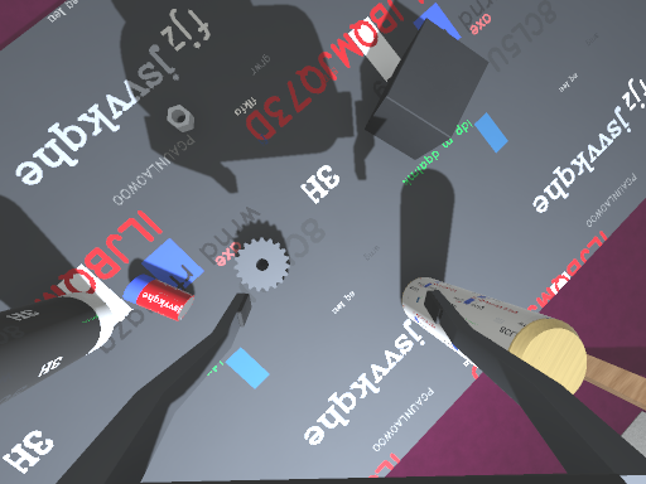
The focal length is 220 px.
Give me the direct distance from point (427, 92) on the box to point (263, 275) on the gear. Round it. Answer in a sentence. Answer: A string stretched from point (427, 92) on the box to point (263, 275) on the gear would measure 0.22 m.
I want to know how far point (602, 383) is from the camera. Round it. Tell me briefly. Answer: The distance from the camera to point (602, 383) is 0.92 m.
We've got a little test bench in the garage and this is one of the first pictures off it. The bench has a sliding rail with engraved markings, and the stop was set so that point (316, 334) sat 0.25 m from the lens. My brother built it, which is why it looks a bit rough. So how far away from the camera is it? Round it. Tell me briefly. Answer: The distance between the lens and point (316, 334) is 0.25 m.
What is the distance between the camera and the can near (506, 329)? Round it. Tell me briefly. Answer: The depth of the can near (506, 329) is 0.14 m.
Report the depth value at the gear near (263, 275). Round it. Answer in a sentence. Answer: Seen from the camera, the gear near (263, 275) lies at a depth of 0.22 m.
